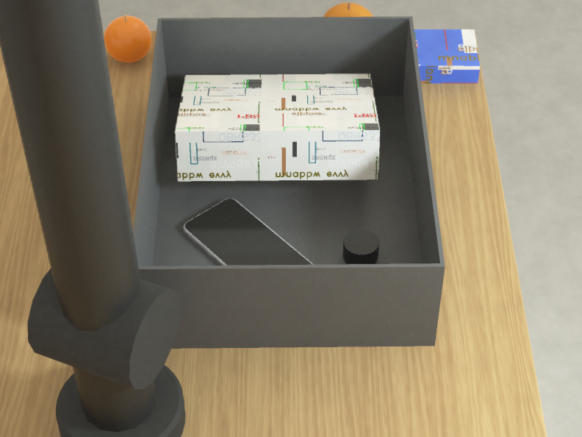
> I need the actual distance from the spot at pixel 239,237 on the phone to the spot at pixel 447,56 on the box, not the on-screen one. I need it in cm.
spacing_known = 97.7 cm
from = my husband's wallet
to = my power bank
39.2
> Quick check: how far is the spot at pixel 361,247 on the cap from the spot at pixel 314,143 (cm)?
12.4
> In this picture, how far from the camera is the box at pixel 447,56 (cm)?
151.9
